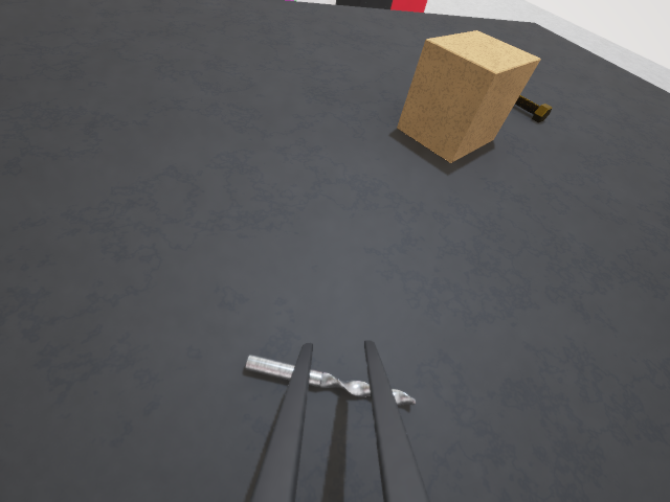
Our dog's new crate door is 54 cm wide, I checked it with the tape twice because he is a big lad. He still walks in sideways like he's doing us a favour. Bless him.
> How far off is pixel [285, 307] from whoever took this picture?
18.8 cm
